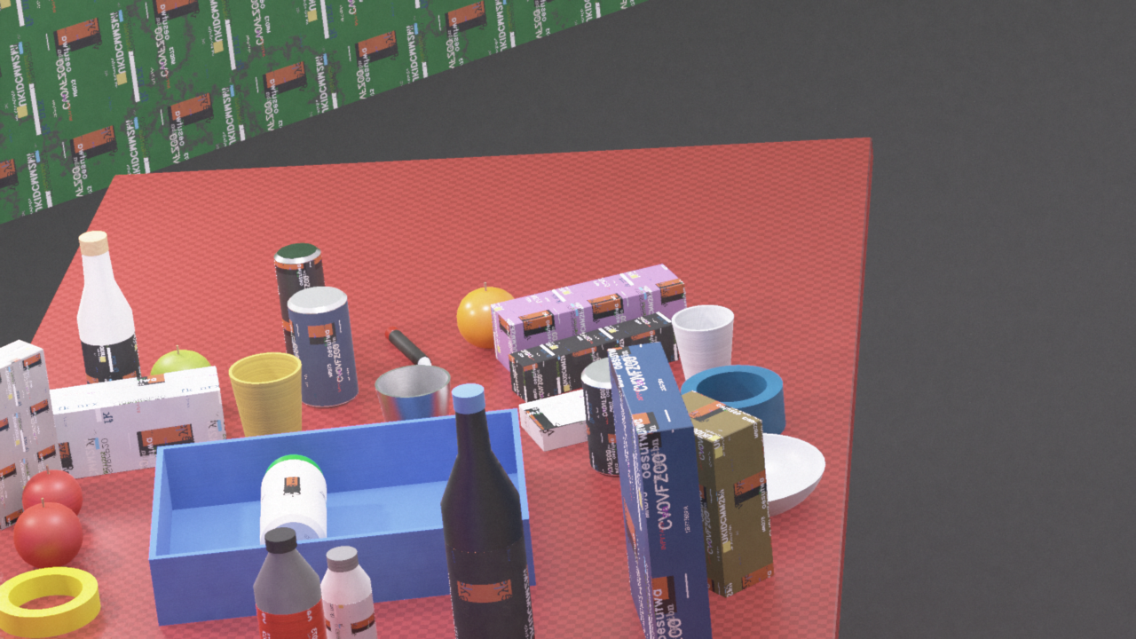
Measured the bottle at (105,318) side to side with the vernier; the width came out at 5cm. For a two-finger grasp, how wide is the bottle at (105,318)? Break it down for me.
True size ≈ 5.0 cm, as given
So the width is 5.0 cm.
